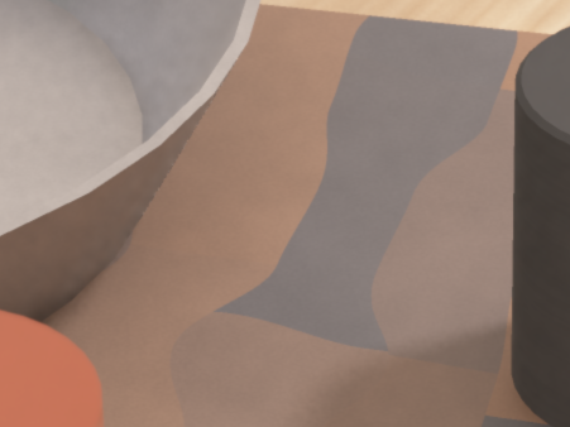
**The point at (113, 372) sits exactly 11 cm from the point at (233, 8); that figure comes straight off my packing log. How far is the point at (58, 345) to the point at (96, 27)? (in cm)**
62.7

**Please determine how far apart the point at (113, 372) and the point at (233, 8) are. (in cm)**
11

